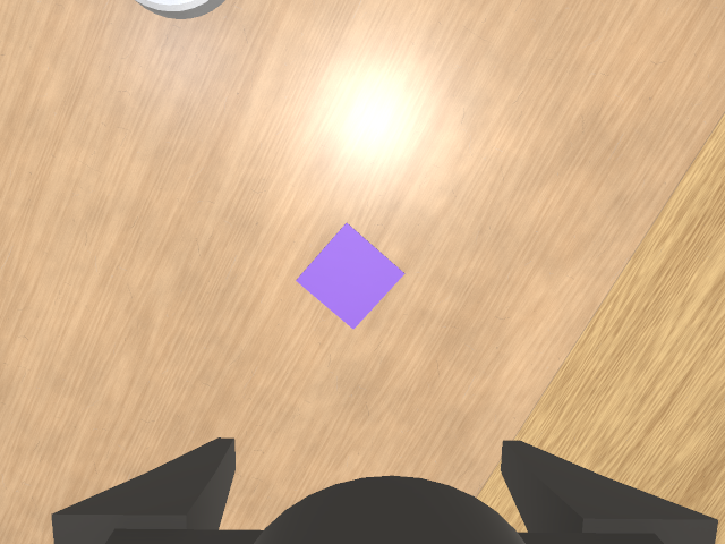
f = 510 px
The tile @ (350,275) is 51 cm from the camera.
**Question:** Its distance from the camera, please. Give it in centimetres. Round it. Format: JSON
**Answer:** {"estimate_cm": 51}

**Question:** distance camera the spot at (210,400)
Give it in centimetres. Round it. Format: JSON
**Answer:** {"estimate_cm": 53}

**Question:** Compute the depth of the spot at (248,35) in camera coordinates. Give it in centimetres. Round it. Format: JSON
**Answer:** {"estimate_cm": 47}

